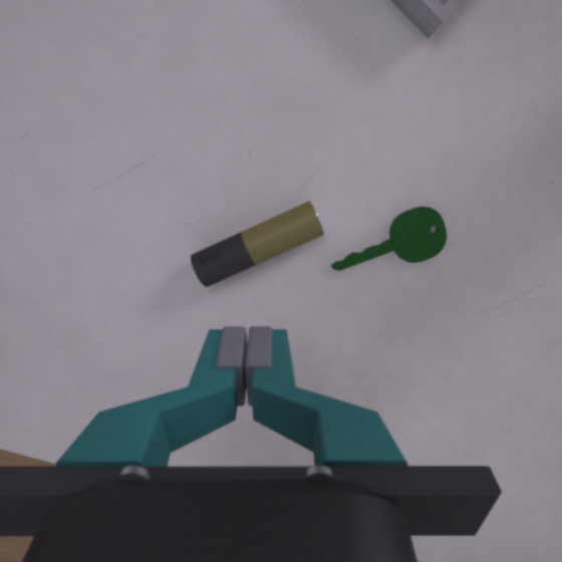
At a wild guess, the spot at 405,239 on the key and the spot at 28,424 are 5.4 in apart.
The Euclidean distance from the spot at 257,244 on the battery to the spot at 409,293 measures 3.5 in.
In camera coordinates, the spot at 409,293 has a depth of 8 in.
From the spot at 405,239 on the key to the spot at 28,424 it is 9.4 in.
